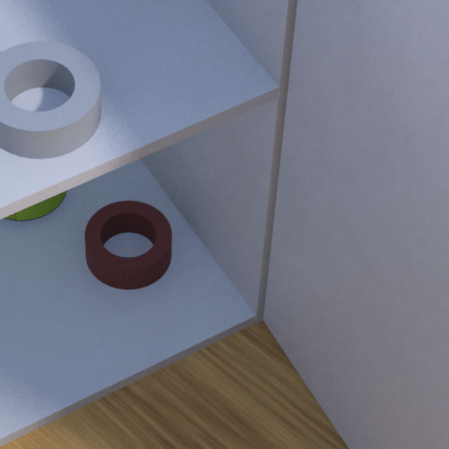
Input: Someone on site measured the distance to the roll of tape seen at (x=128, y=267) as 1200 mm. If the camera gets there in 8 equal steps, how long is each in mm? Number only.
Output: 150
